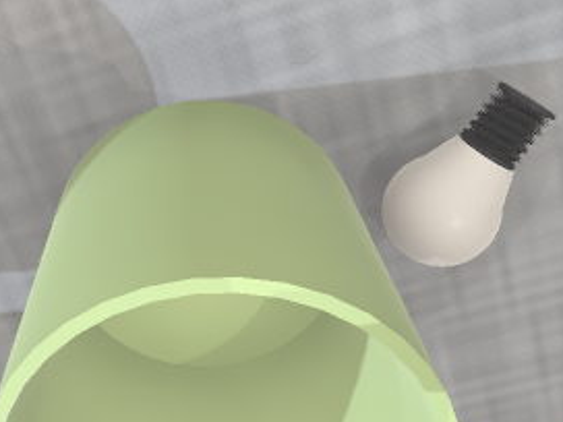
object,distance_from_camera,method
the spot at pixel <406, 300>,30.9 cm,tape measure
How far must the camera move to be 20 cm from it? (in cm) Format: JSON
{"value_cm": 10.9}

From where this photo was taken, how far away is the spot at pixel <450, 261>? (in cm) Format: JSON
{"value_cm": 26.5}

